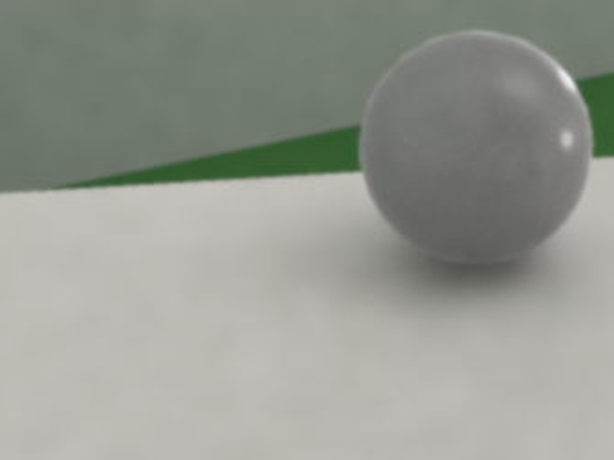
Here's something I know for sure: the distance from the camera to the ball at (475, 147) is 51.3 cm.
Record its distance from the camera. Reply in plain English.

That's 51.3 cm.

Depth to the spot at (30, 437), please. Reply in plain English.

47.2 cm from the camera.

